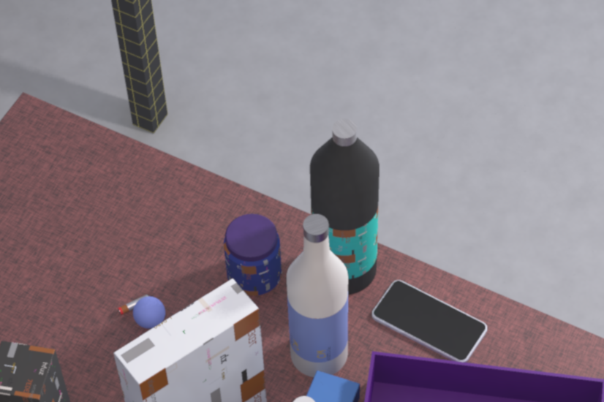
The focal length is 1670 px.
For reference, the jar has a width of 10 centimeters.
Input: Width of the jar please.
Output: 10 centimeters
